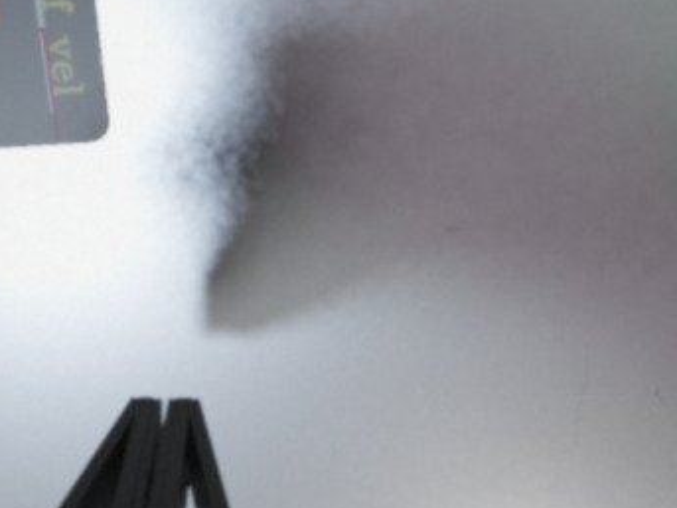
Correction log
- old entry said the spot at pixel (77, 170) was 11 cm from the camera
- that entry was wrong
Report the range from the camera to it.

Depth: 14 cm.

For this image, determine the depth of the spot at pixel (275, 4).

13 cm.

